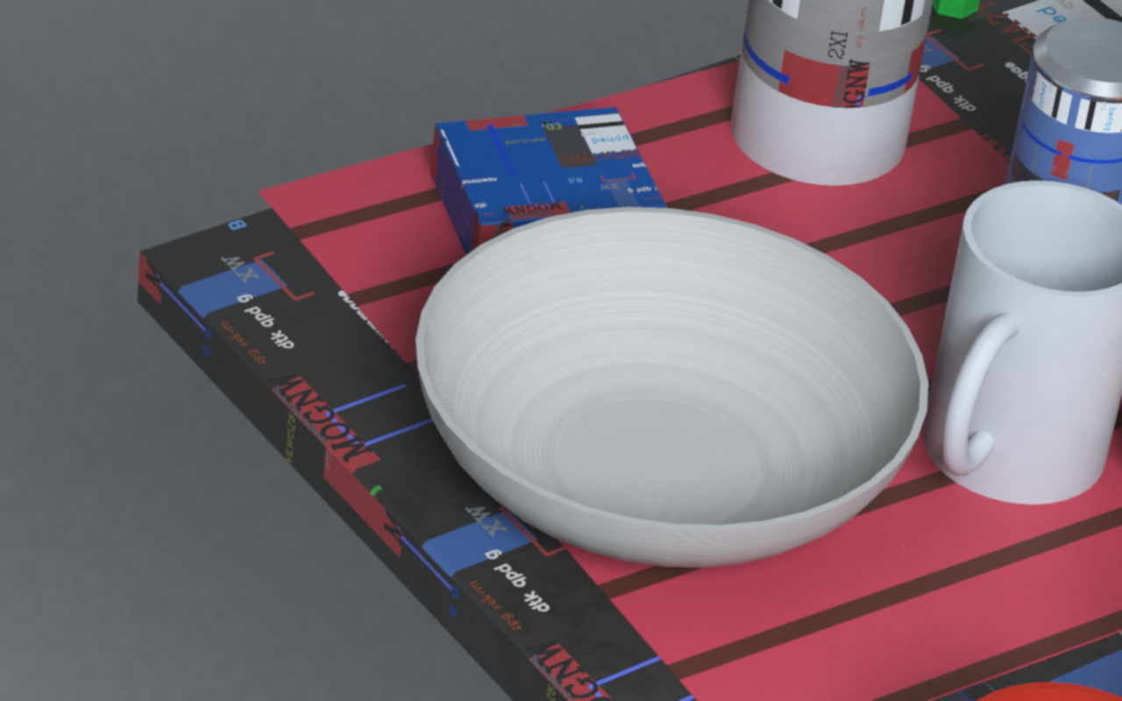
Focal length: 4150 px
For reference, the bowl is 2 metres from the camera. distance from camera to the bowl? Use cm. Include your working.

Depth ≈ 200.0 cm (as stated)
So the depth is 200.0 cm.
